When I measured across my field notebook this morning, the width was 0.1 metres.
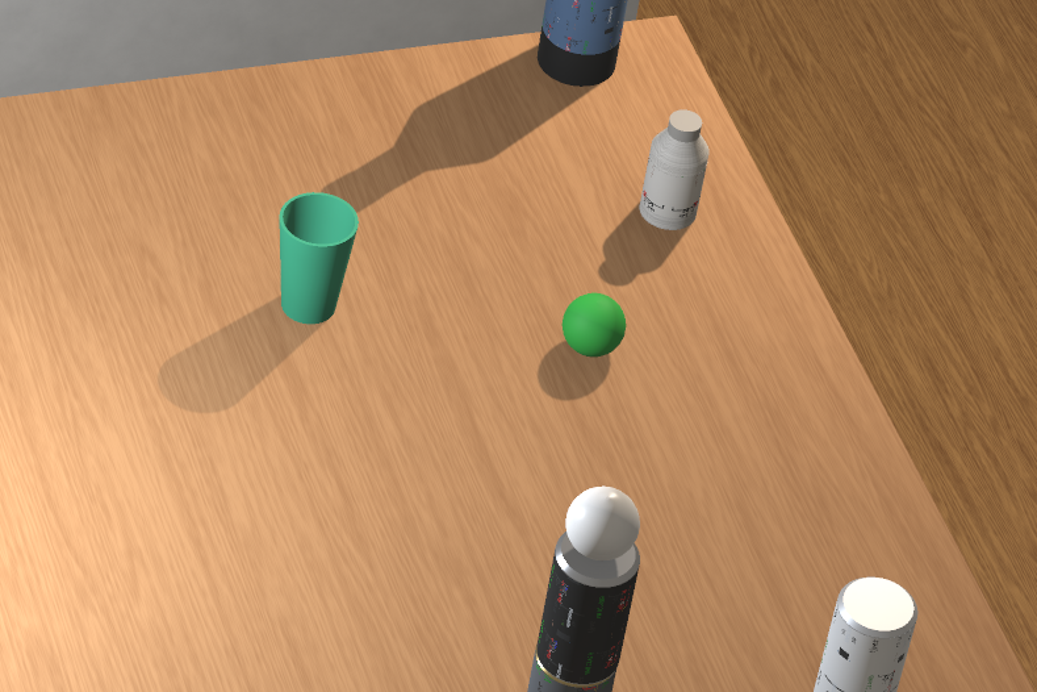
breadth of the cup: 0.06 metres
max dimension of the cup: 0.12 metres
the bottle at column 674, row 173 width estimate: 0.05 metres
